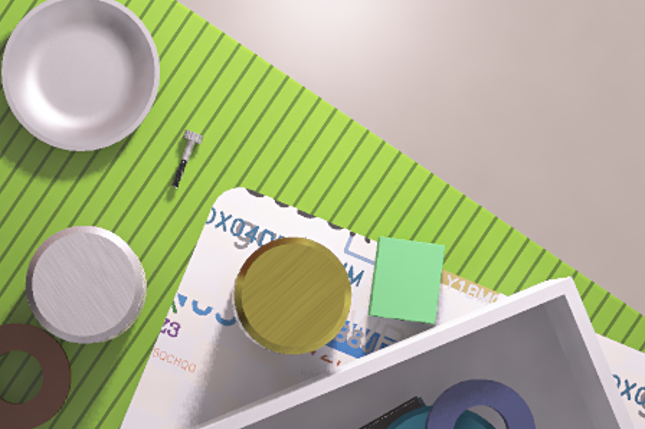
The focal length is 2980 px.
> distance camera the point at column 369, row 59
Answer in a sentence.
The point at column 369, row 59 is at a depth of 2.45 m.
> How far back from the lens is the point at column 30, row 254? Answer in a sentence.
The point at column 30, row 254 sits 1.78 m from the camera.
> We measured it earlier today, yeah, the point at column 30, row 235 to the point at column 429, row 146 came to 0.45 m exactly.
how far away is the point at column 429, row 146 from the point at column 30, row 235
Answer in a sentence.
Measured in 3D, the distance from the point at column 30, row 235 to the point at column 429, row 146 is 0.45 m.
